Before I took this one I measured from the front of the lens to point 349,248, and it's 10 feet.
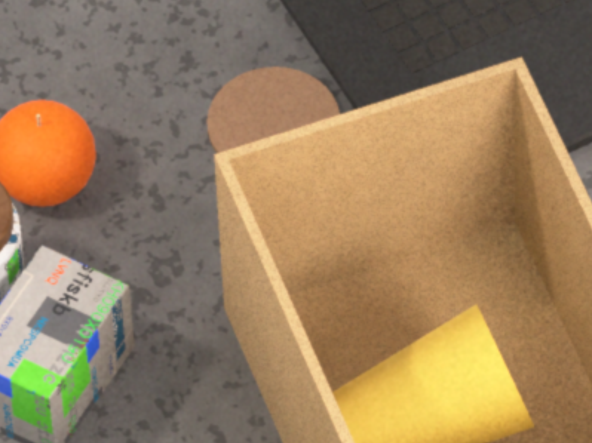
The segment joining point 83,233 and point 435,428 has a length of 0.8 feet.
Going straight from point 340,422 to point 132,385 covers 0.6 feet.
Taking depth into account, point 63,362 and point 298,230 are 0.4 feet apart.
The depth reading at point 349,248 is 10 feet.
